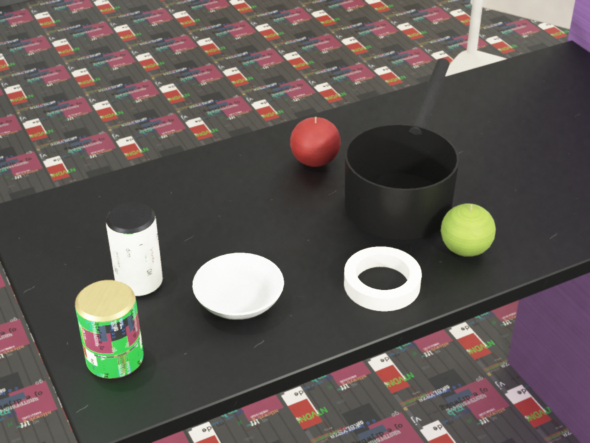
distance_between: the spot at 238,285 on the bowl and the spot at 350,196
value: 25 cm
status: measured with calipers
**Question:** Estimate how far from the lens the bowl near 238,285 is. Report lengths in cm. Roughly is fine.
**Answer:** The depth is 157 cm.

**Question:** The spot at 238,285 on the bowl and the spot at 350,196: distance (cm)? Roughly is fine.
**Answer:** It's 25 cm.

